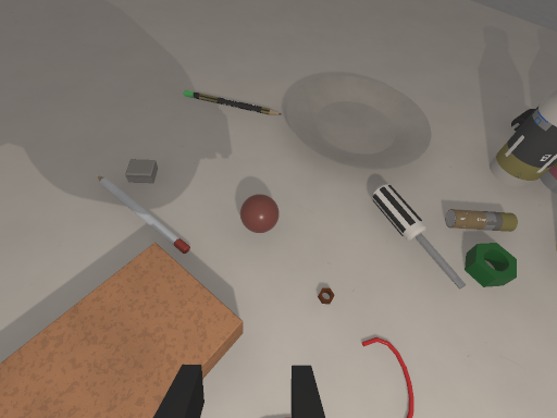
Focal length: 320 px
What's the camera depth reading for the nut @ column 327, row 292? 299mm
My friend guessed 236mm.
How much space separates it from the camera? 299mm
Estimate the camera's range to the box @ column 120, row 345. 229mm
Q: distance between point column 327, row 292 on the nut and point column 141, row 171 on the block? 236mm
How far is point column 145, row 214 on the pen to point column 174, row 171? 72mm
